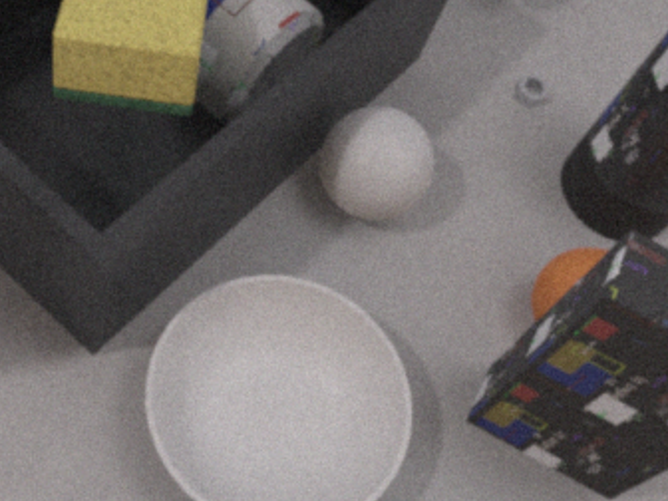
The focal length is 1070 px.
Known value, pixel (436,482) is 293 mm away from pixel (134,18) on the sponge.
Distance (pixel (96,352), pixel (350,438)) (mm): 146
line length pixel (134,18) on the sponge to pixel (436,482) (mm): 293
